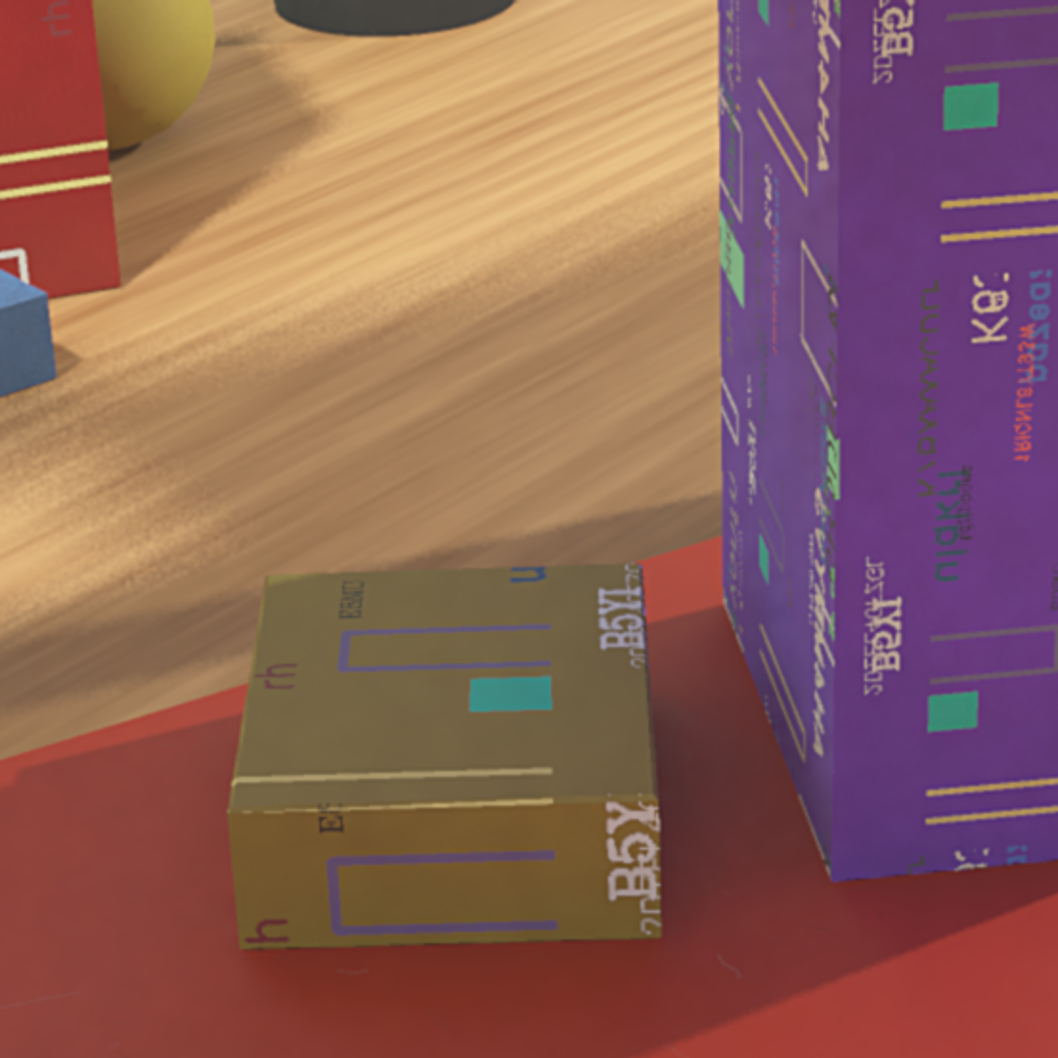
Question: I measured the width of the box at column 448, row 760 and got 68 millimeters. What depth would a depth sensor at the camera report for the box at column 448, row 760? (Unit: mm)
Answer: Approximately 525 millimeters

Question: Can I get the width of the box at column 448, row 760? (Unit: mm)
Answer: 68 millimeters

